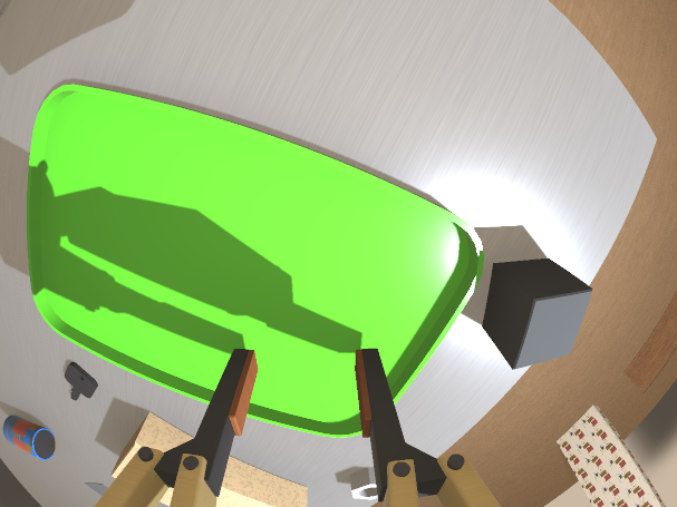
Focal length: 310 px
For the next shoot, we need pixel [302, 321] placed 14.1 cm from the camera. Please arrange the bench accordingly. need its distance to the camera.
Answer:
11.9 cm.
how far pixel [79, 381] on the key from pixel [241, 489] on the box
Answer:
12.2 cm.
